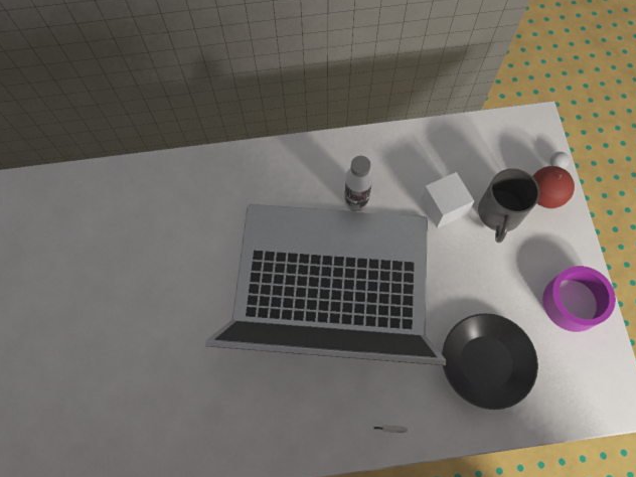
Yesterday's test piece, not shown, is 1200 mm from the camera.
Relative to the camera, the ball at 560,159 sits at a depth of 1041 mm.
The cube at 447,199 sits 987 mm from the camera.
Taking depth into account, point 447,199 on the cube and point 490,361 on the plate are 263 mm apart.
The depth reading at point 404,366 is 953 mm.
